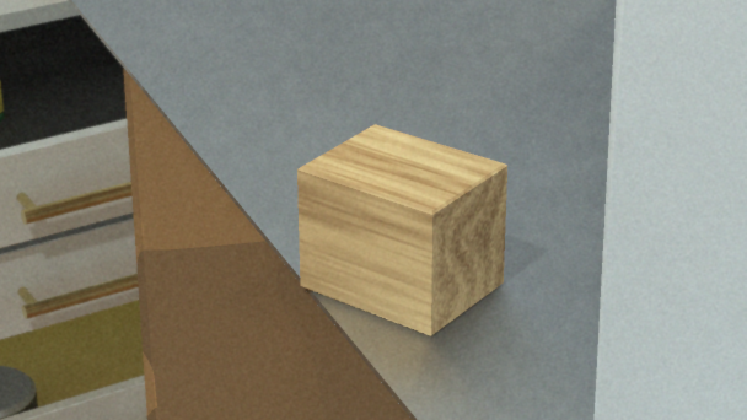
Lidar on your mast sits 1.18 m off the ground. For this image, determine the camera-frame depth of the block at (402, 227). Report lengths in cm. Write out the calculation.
Real span ≈ 5.2 cm
Opposite edges: (299, 198), (502, 260)
Apparent span = √((502 − 299)² + (260 − 198)²) = 212 px
Focal length ≈ 1740 px
Distance from the camera = focal length × real span / apparent span = 1740 × 5.2 / 212 = 42.7 cm
